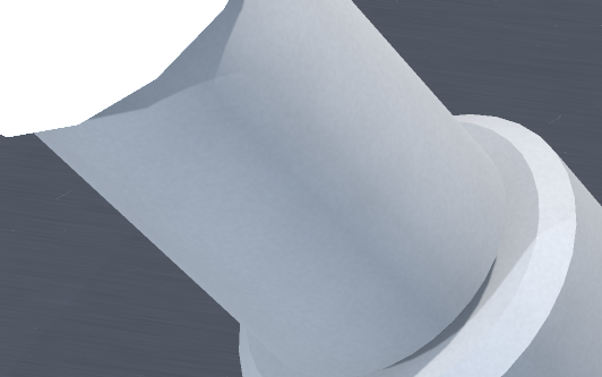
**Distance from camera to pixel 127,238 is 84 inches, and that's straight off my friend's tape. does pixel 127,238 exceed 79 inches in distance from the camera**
Yes

